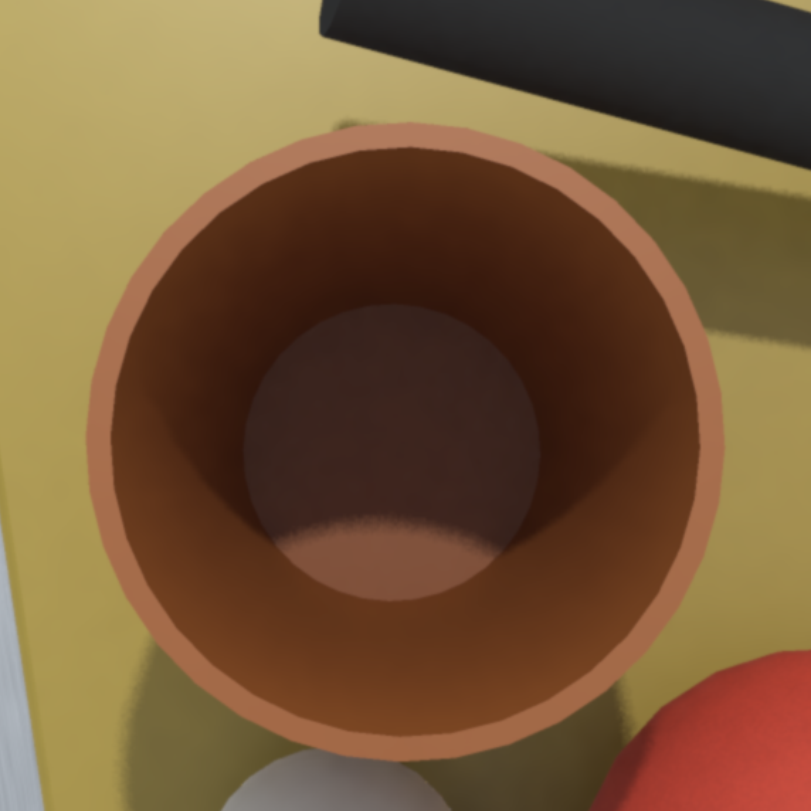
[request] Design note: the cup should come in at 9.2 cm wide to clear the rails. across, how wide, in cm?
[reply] 7.7 cm
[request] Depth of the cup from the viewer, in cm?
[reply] 43 cm
